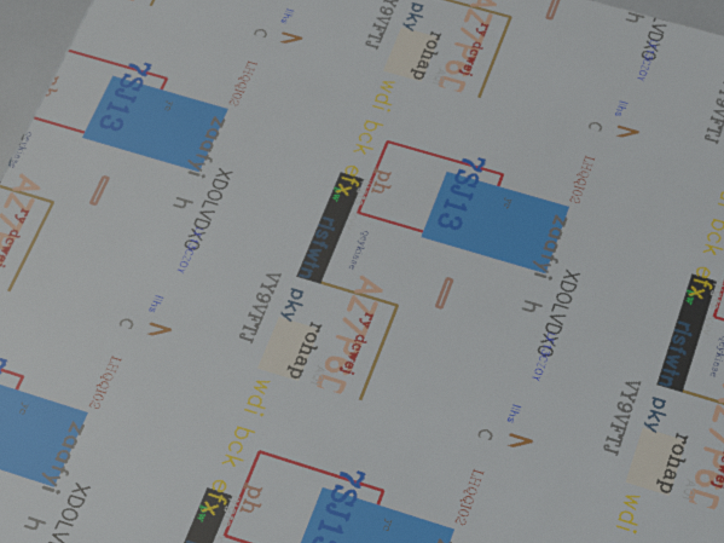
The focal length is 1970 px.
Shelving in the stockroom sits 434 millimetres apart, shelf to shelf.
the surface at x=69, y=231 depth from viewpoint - 361 millimetres
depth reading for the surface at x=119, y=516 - 333 millimetres
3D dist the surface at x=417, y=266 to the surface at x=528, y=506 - 50 millimetres
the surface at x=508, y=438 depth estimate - 339 millimetres
